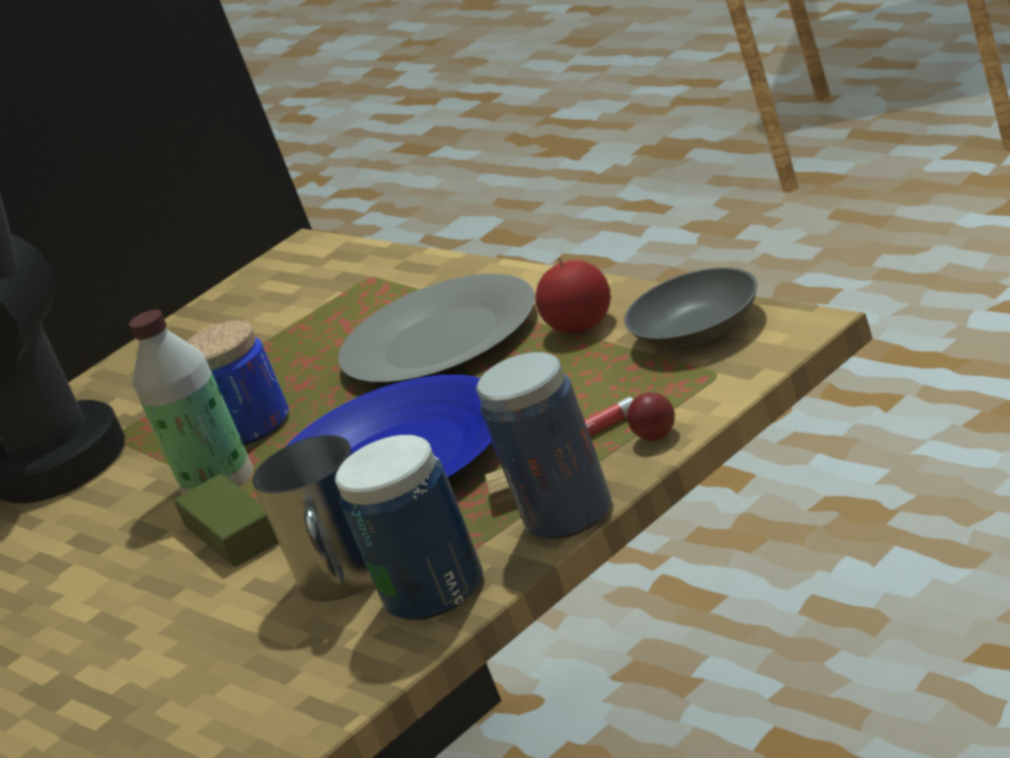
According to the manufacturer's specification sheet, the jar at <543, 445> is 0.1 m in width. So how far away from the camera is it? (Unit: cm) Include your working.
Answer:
Real span ≈ 10.0 cm, as given
Edge pixels: (500, 462), (587, 429)
Span in pixels = √((587 − 500)² + (462 − 429)²) = 93 px
Focal length ≈ 2330 px
Distance = focal length × real span ÷ span in pixels = 2330 × 10.0 ÷ 93 = 250.5 cm
